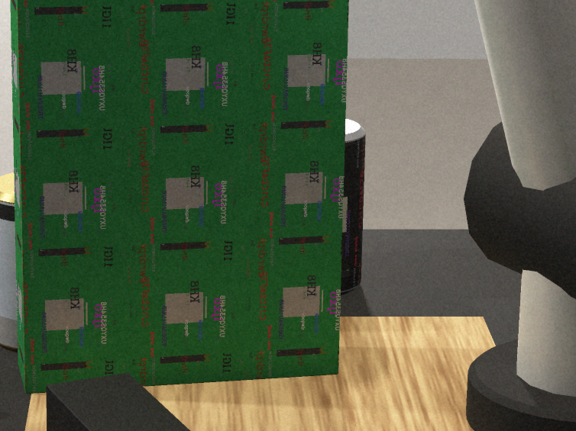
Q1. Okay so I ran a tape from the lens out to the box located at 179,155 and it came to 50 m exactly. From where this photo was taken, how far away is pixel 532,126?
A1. 45.4 inches

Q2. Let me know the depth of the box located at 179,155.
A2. 50 m can't be right. It looks like about 49.7 inches.

